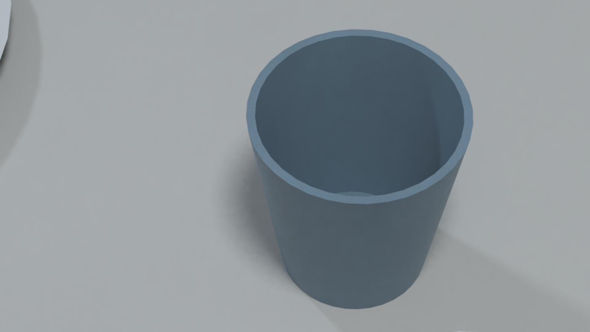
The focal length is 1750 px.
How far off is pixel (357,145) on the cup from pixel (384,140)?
1.1 cm
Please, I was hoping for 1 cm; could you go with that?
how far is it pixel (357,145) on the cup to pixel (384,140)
1.1 cm
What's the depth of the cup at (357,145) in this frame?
64 cm
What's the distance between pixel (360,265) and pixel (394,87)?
6.6 cm
